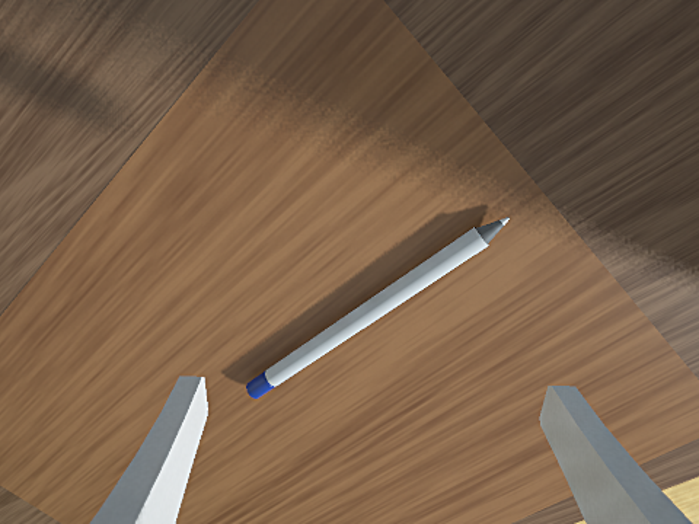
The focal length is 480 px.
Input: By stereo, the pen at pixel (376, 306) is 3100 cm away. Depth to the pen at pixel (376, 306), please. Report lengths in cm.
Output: Roughly 17.5 cm. The 3100 cm figure must have the wrong number or unit.
